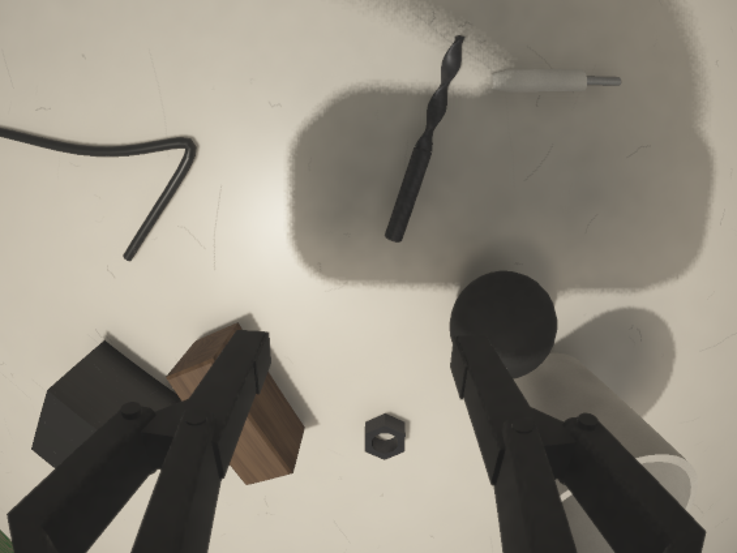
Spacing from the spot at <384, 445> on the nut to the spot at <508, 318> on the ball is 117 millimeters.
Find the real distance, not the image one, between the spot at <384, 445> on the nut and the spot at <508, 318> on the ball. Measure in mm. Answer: 117 millimeters.
